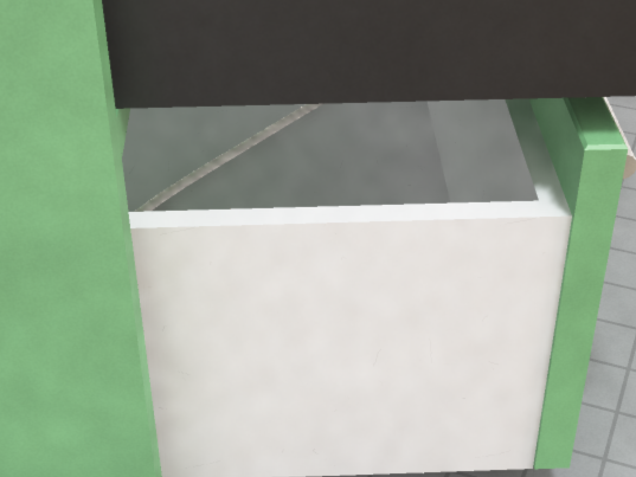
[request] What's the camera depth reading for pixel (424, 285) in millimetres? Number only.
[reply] 345
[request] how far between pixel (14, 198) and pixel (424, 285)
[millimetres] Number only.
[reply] 122
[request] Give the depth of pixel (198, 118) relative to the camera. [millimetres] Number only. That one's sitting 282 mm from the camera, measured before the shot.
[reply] 282
